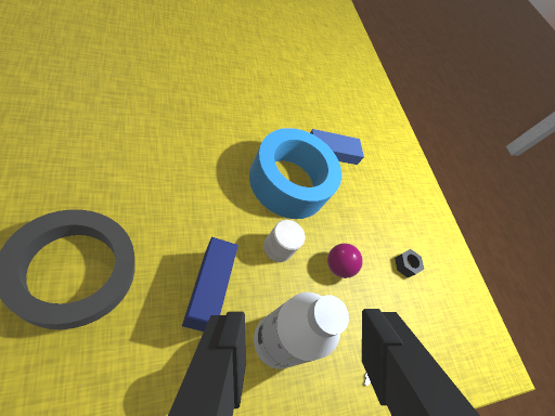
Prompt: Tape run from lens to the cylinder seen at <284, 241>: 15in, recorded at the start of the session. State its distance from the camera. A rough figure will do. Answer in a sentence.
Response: That's 15in.

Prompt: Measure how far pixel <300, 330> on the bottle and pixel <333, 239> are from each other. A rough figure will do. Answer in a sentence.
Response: I get 8in.

